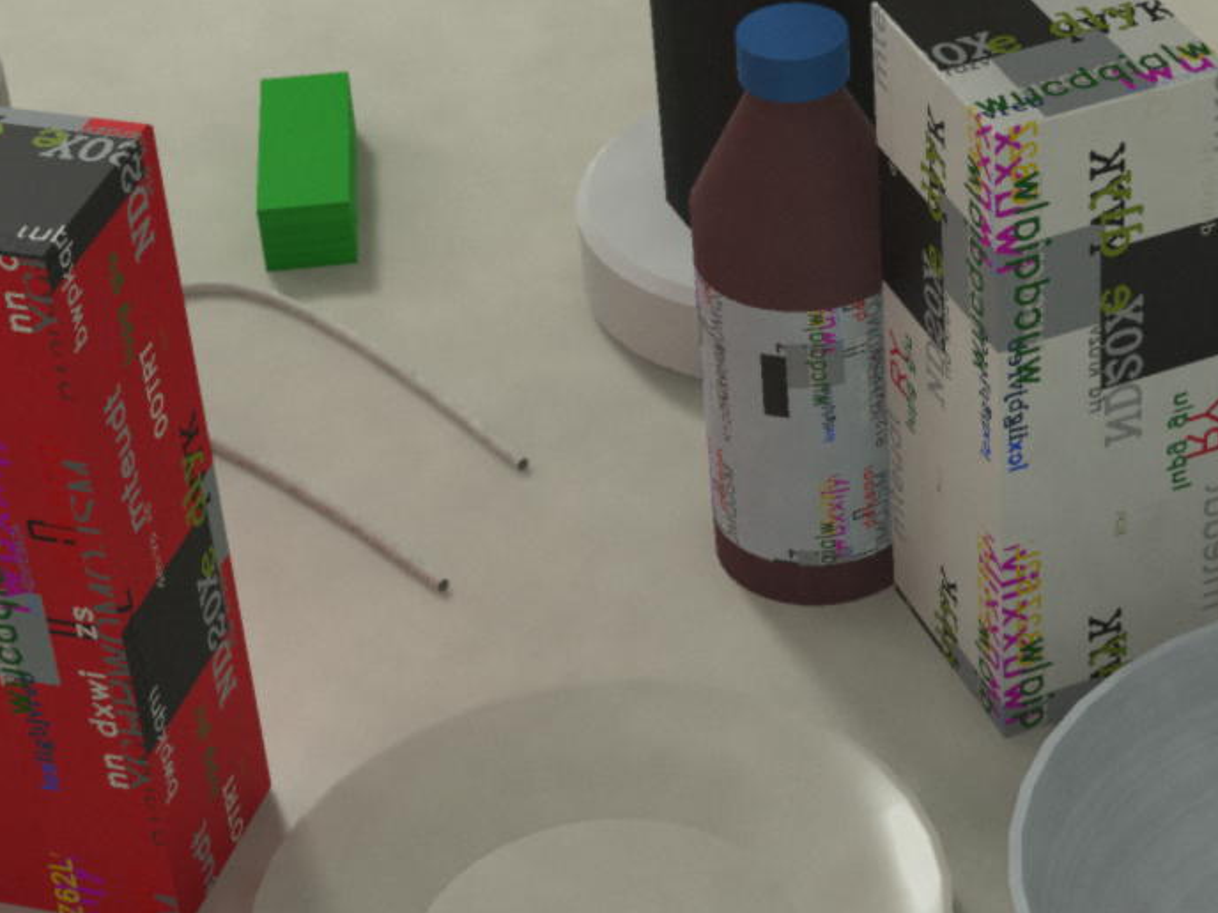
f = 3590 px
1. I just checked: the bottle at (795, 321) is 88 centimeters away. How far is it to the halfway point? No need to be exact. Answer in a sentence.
That would be 44 centimeters.
